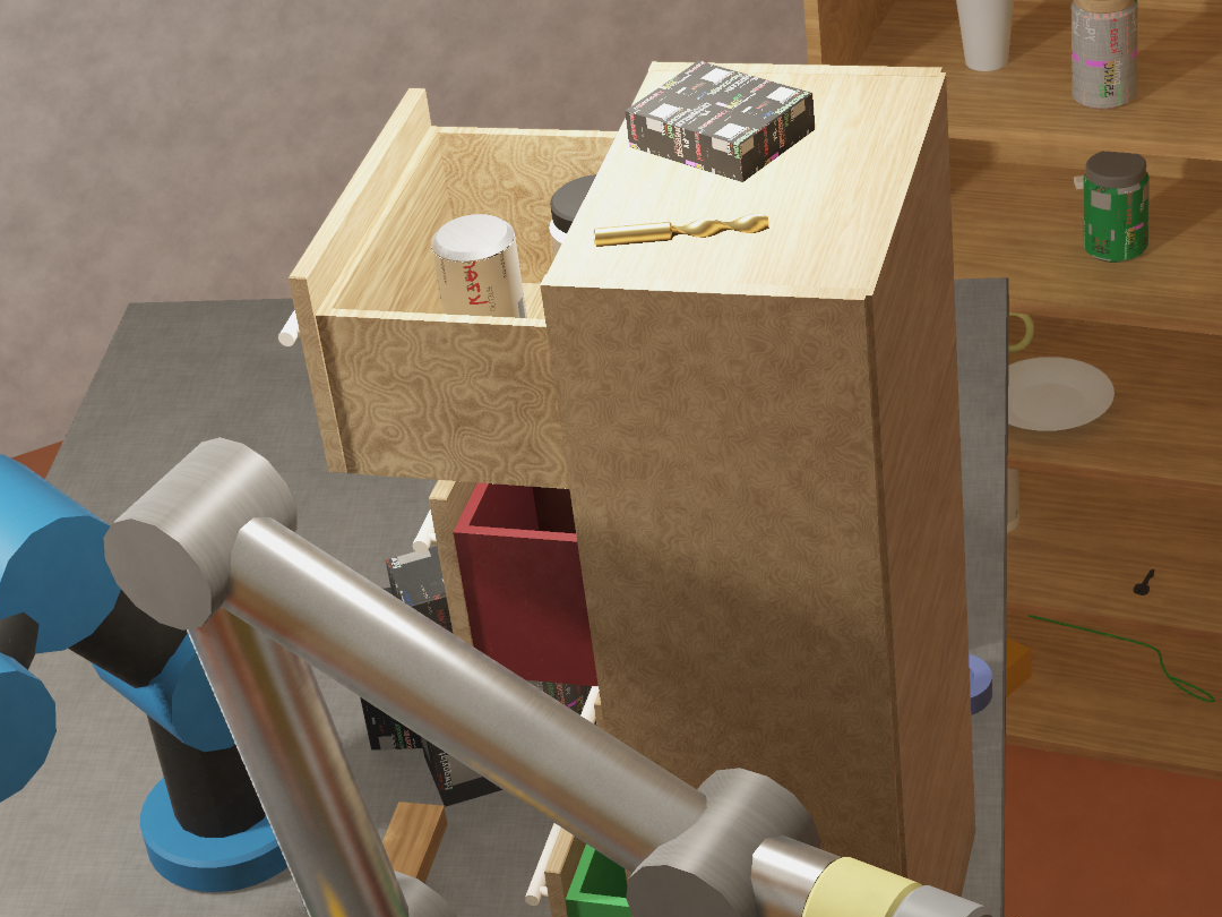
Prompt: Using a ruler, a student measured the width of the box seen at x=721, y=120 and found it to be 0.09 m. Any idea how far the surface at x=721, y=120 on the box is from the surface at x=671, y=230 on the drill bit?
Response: about 0.09 m

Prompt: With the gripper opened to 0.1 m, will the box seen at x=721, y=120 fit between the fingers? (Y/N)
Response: Y

